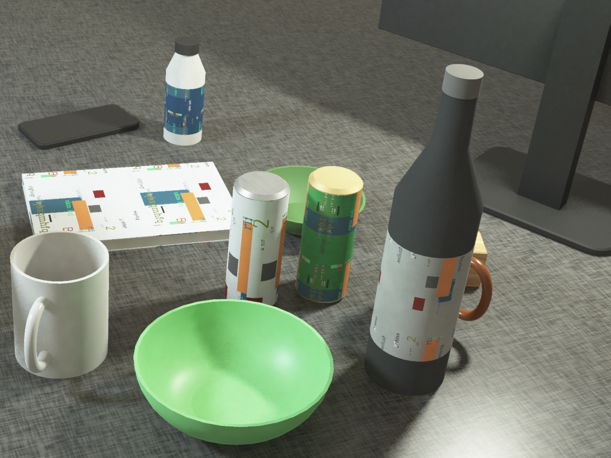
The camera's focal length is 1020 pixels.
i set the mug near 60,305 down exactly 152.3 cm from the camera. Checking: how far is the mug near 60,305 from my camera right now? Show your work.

Depth = 152.3 cm, as given
Answer: 152.3 cm
